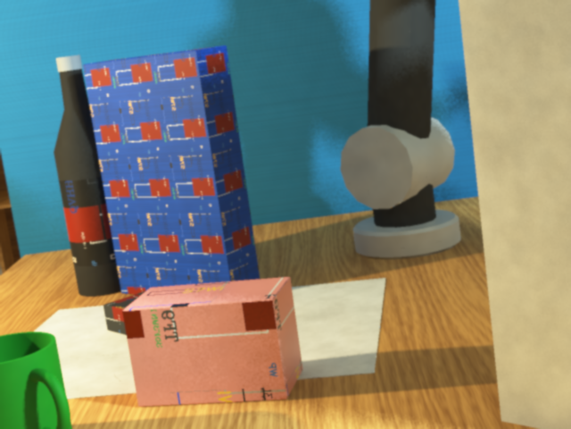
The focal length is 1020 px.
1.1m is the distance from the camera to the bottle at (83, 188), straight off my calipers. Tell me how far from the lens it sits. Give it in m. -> 1.1
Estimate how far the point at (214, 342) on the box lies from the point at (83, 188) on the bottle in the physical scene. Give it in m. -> 0.416
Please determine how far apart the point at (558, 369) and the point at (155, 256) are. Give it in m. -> 0.552
